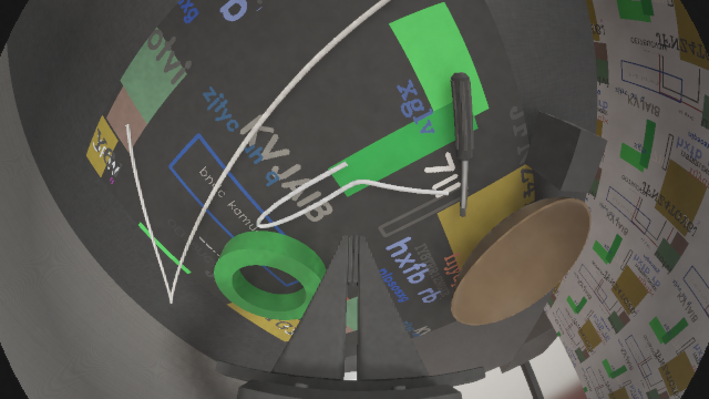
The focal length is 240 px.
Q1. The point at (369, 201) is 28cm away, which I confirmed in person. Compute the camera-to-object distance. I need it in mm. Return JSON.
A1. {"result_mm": 280}

